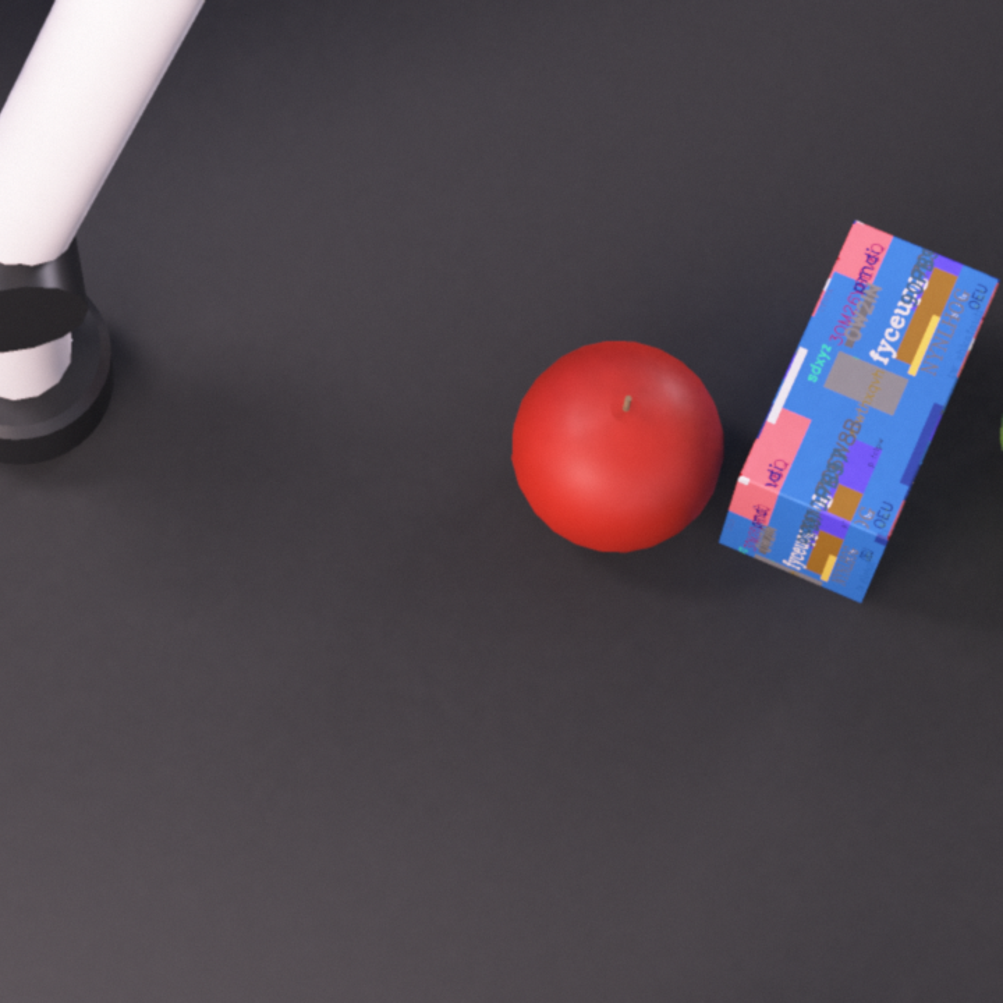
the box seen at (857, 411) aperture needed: 6 cm
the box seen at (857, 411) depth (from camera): 145 cm
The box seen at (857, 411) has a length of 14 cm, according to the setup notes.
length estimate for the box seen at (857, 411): 14 cm
